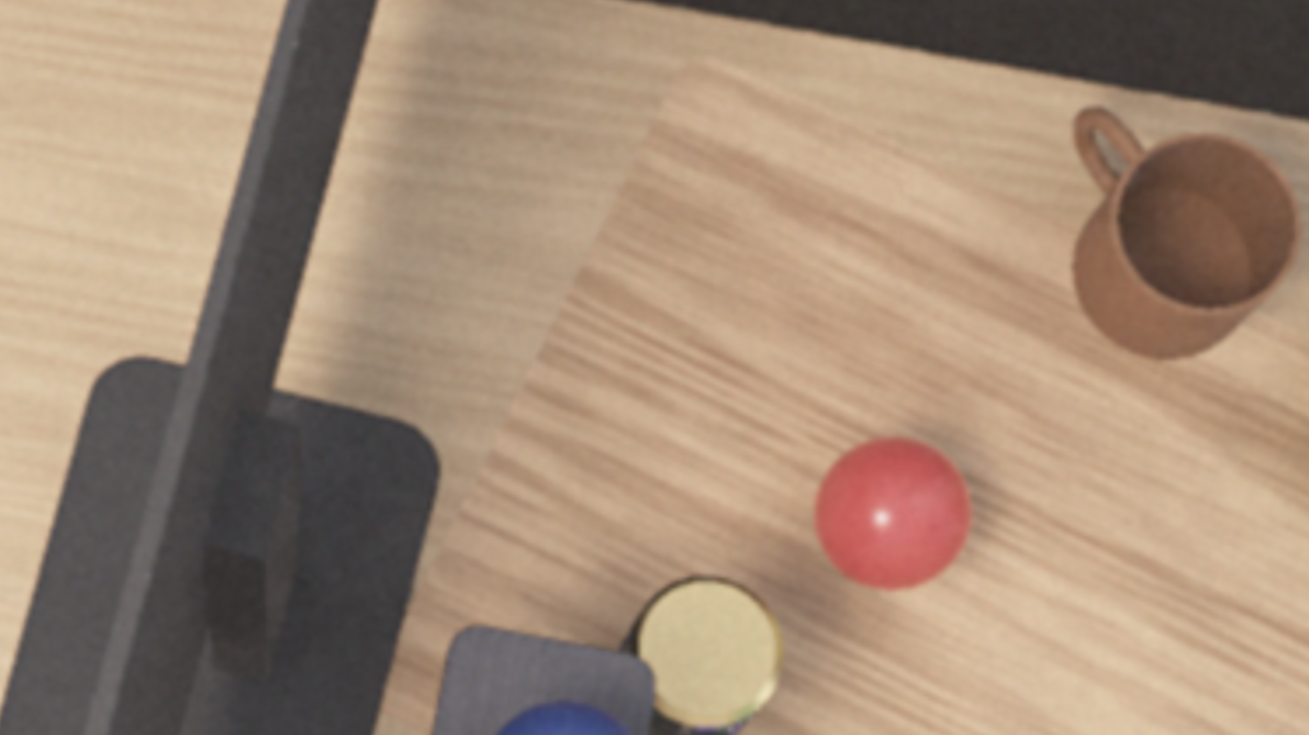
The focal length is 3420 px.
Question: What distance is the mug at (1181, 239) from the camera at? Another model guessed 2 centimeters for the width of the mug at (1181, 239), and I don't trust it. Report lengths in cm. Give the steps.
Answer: True span ~ 9.9 cm
Edge pixels: (1079, 232), (1300, 232)
Span in pixels = 1300 - 1079 = 221 px
Distance from the camera = focal length * true span / span in pixels = 3420 * 9.9 / 221 = 153.2 cm
